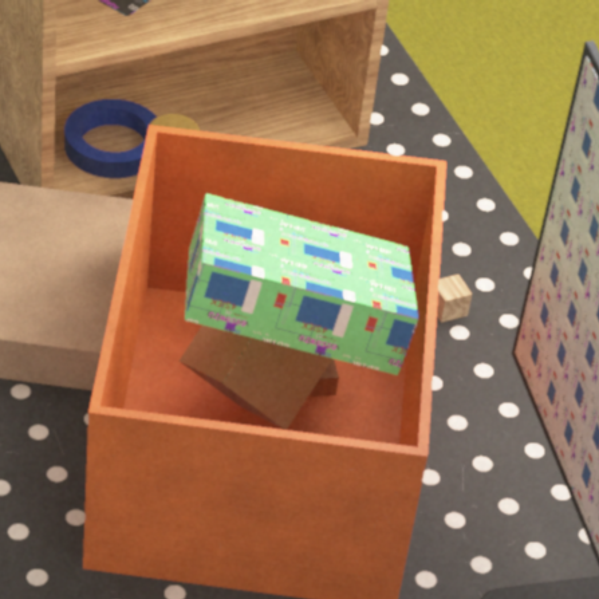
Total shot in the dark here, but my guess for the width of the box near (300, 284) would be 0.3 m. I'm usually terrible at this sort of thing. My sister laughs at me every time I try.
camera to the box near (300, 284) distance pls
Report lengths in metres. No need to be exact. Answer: Approx. 2 m.
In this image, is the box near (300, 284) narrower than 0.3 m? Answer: Yes.
